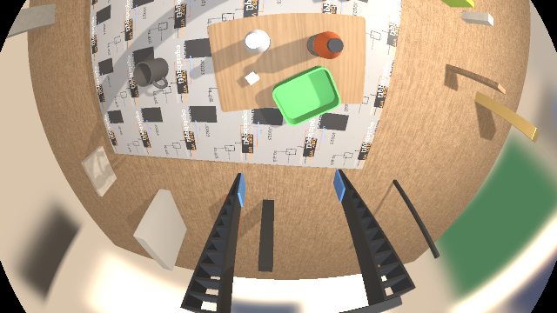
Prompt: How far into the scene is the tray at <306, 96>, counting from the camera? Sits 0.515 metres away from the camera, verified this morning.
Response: 0.515 metres.

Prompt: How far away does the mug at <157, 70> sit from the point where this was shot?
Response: 0.399 metres.

